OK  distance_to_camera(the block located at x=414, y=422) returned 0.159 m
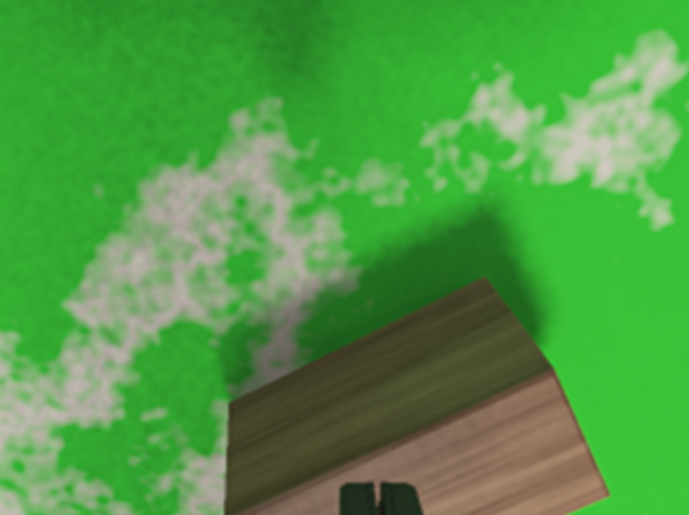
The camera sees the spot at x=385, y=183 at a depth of 0.186 m.
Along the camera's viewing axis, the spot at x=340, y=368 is 0.192 m out.
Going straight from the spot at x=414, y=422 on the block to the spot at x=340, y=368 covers 0.038 m.
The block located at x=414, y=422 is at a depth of 0.159 m.
